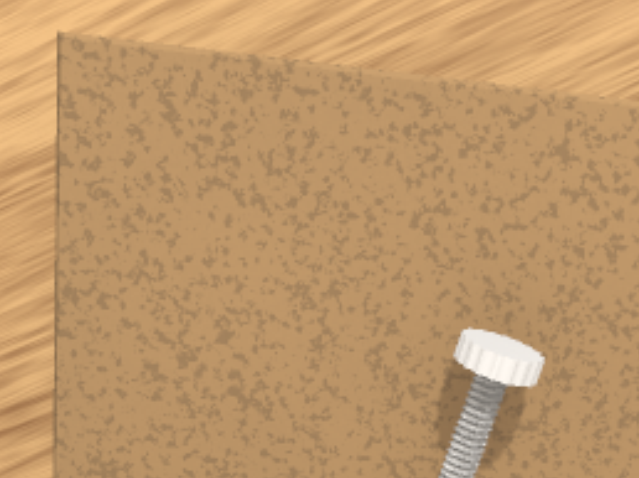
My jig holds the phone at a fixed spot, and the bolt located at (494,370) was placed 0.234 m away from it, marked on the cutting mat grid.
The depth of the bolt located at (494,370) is 0.234 m.
